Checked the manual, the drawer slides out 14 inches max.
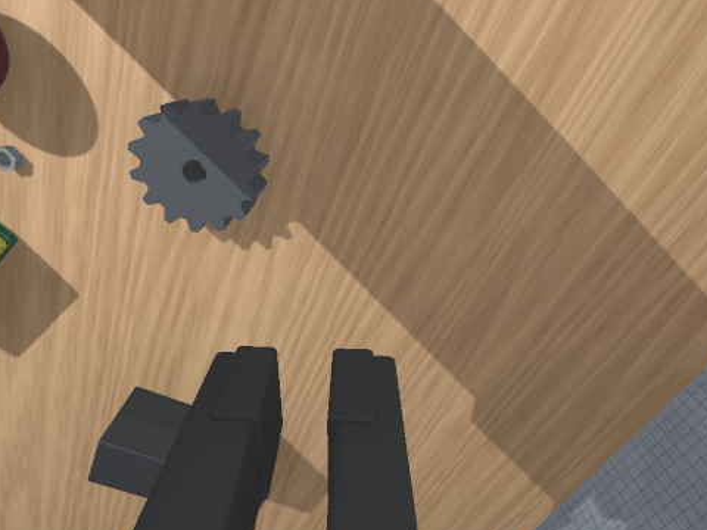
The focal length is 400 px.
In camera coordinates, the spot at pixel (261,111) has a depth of 7 inches.
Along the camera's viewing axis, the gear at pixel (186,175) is 6 inches out.
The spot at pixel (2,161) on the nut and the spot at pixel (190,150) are 4 inches apart.
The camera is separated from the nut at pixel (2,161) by 7 inches.
